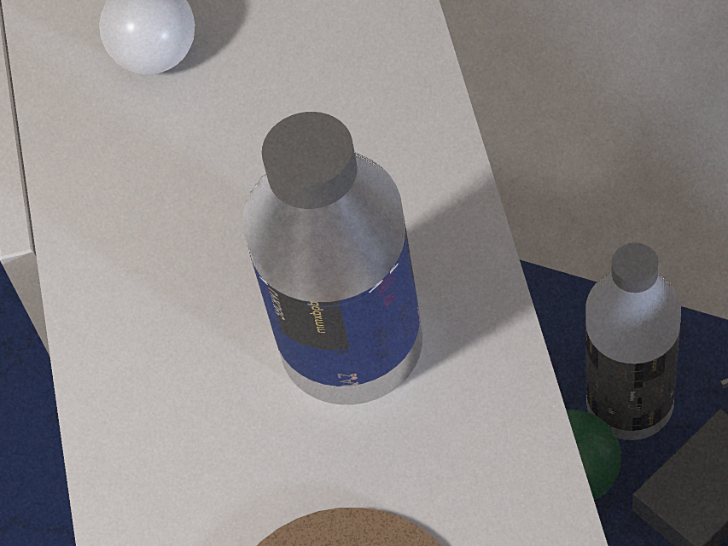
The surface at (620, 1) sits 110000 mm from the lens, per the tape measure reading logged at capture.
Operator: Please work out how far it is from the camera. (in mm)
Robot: That 110000 mm doesn't fit this picture. I'd estimate 2563 mm.
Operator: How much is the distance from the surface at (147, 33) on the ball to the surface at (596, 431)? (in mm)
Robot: It comes to 599 mm.
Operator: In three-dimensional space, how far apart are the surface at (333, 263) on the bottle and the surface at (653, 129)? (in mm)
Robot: They're about 1882 mm apart.
